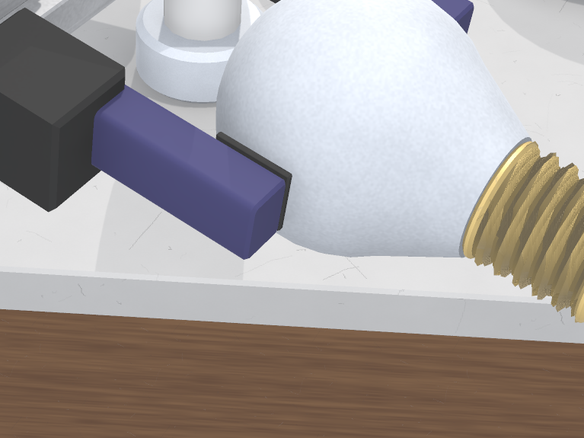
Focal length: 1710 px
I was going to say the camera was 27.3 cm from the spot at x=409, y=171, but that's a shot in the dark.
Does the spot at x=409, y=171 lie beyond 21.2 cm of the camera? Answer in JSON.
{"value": true}
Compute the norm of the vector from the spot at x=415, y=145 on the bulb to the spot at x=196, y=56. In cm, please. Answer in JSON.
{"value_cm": 64.3}
